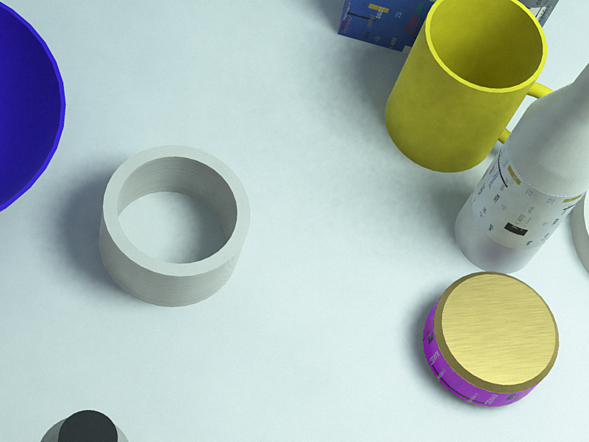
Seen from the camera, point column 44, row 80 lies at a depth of 0.86 metres.
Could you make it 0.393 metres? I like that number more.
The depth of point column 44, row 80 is 0.86 metres.
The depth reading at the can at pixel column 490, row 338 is 0.844 metres.
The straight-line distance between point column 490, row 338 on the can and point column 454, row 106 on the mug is 0.154 metres.
